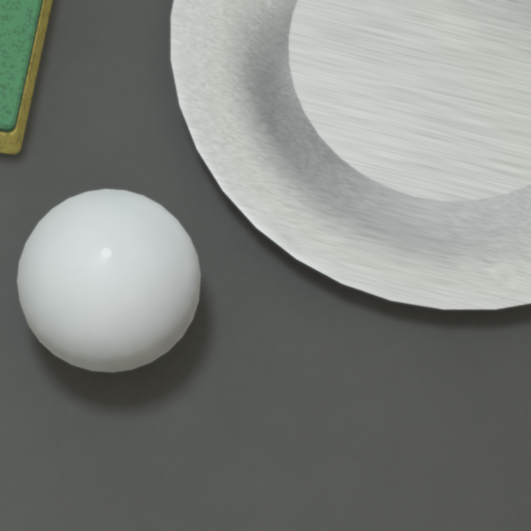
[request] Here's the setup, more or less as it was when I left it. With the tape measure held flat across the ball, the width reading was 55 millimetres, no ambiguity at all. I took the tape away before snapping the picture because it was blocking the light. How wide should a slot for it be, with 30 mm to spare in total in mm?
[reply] That comes to 85 mm.
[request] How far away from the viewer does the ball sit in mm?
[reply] The depth is 463 mm.
